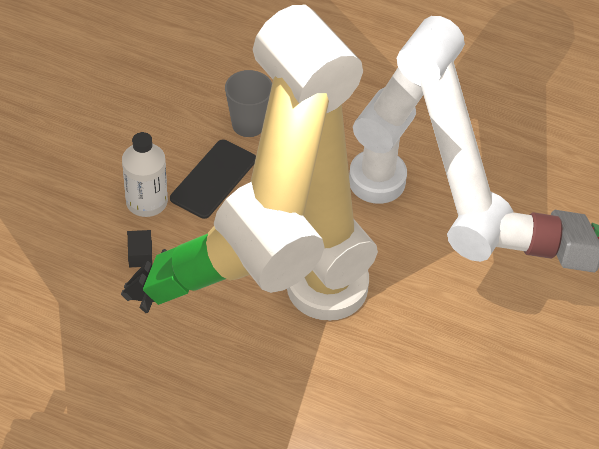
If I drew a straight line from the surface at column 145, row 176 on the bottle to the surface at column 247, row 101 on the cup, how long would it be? 0.28 m
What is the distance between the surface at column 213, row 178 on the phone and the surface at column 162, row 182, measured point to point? 0.11 m
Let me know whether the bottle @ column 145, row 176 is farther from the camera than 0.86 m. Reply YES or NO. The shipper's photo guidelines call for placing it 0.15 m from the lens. YES
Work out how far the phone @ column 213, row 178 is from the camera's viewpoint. 2.36 m
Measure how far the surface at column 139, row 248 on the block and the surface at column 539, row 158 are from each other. 0.68 m
